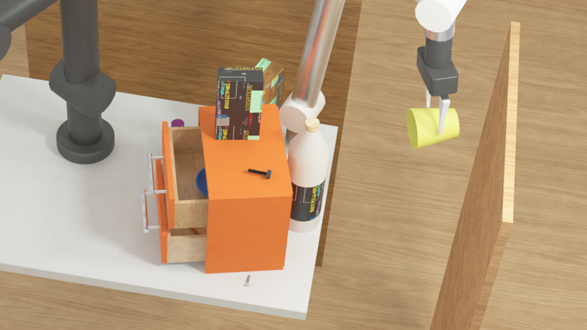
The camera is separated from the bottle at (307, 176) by 281 centimeters.
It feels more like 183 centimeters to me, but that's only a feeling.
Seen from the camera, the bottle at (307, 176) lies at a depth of 281 centimeters.
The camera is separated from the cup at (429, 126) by 279 centimeters.
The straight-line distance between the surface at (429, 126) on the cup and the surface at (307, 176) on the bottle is 28 centimeters.
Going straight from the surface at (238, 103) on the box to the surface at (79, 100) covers 40 centimeters.
